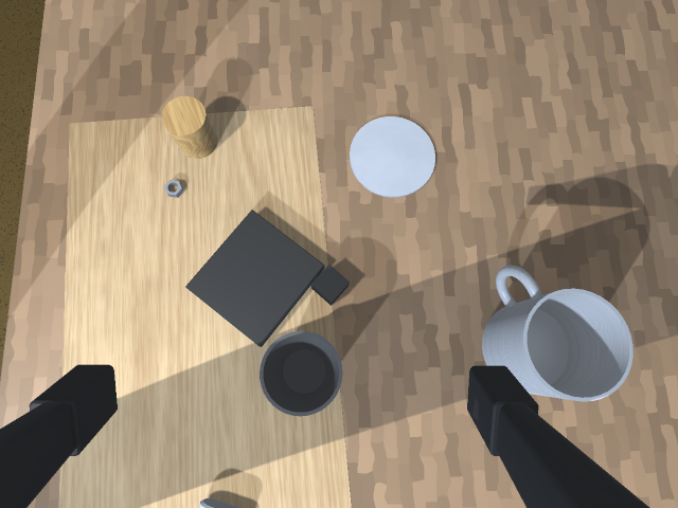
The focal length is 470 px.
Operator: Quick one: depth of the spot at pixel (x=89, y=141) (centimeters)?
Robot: 51.3
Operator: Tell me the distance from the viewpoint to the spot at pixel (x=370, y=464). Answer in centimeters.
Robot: 45.1
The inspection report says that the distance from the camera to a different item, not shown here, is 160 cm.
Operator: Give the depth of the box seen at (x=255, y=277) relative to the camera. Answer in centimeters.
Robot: 46.5
